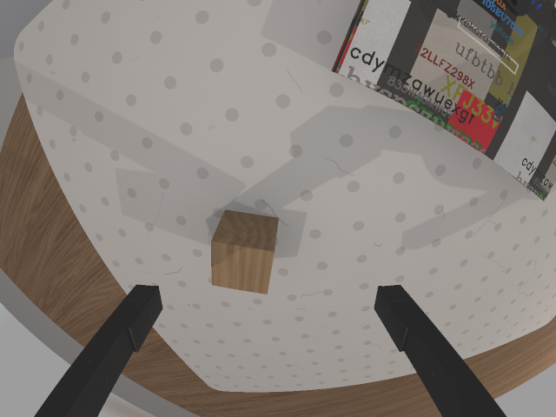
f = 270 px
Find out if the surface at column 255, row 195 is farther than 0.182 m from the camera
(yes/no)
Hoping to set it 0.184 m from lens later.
No
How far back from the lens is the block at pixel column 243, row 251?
0.126 m
